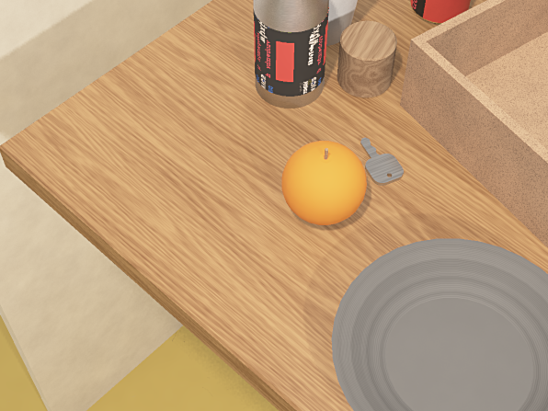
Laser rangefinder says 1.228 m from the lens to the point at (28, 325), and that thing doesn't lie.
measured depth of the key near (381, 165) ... 0.722 m
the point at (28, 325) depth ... 1.228 m
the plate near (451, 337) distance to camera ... 0.632 m
